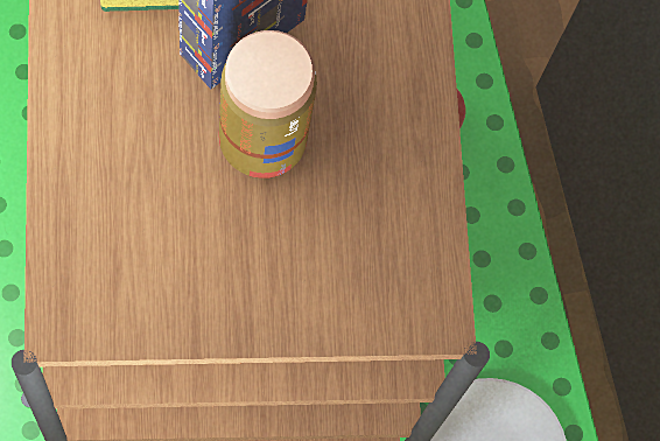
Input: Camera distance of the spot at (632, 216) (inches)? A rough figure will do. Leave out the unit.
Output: 92
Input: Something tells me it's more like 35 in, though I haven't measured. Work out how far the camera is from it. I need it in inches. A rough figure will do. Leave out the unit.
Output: 92
